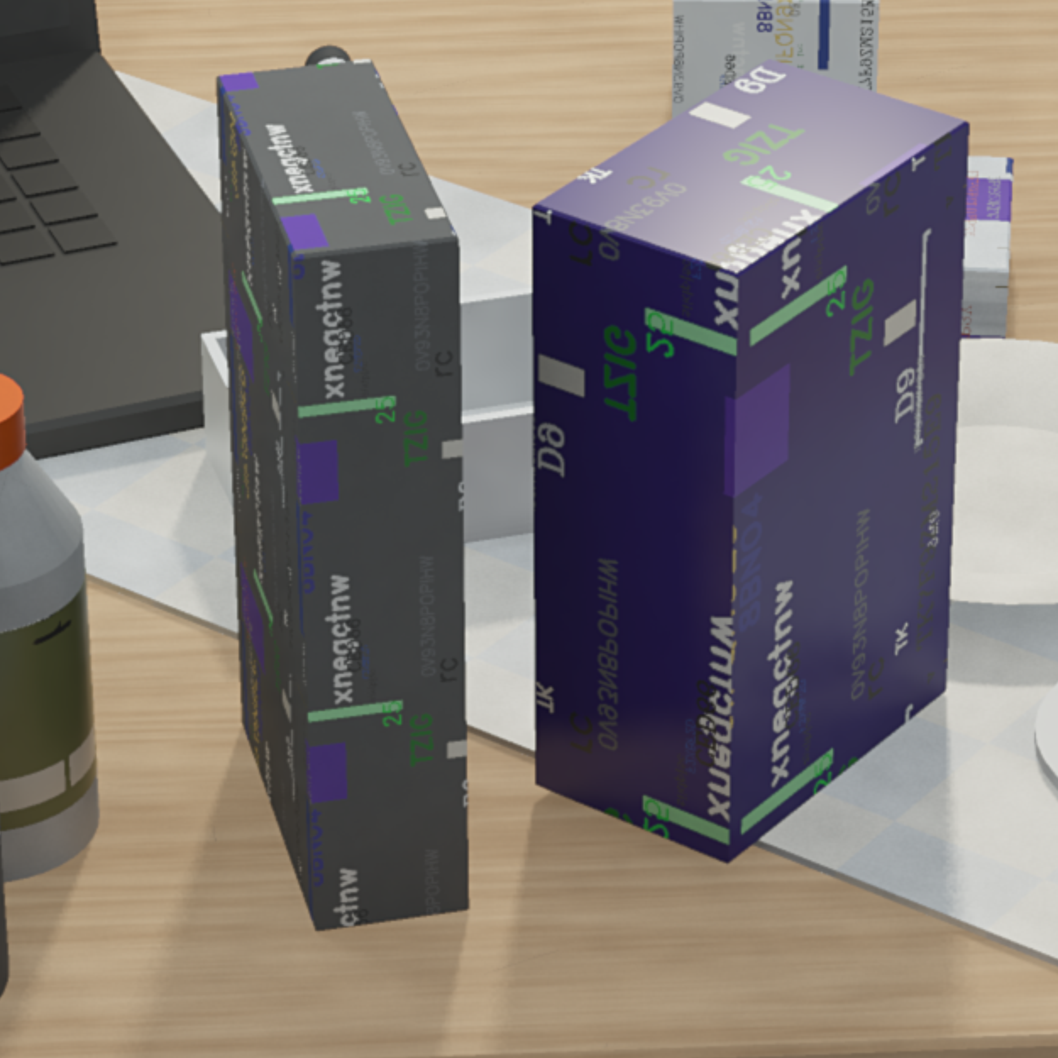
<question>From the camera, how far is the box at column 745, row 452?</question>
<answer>approx. 1.24 m</answer>
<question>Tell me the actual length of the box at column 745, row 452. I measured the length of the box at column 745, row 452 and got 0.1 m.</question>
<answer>0.1 m</answer>
